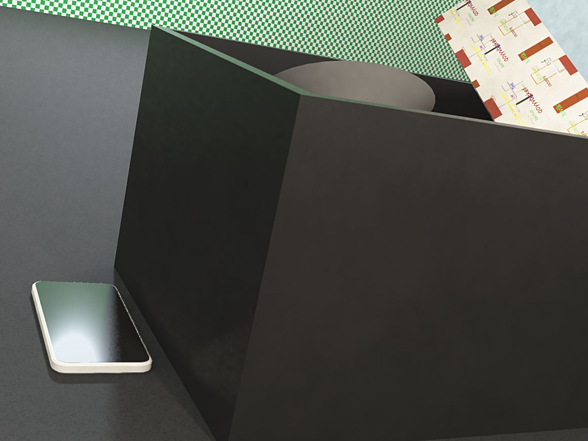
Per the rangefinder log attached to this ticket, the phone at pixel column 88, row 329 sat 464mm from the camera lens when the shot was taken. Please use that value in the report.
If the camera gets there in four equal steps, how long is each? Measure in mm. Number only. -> 116
